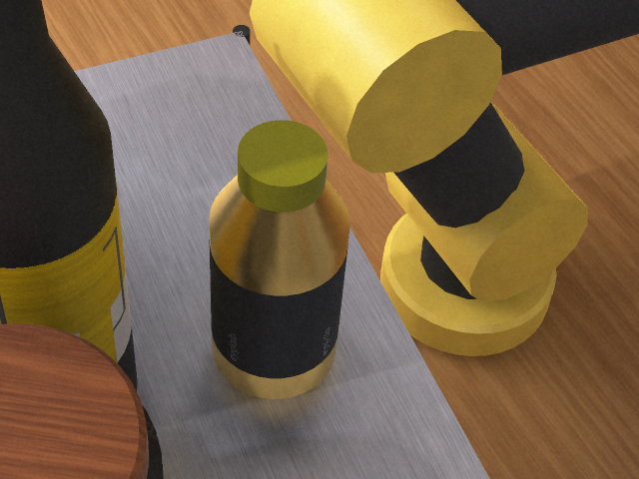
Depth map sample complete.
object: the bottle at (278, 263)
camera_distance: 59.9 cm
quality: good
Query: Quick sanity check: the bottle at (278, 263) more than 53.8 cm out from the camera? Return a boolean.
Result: true
